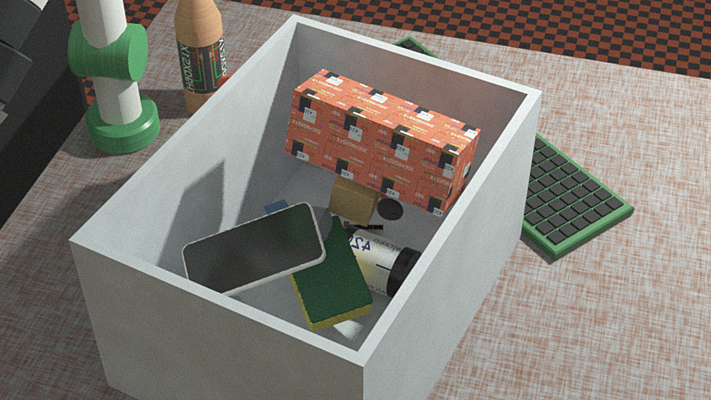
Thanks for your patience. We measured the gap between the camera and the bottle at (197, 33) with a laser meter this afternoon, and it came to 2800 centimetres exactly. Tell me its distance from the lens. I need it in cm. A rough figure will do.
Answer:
That 2800 centimetres doesn't fit this picture. I'd estimate 133 centimetres.
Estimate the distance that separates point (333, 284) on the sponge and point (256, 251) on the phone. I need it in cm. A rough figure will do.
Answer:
10 centimetres
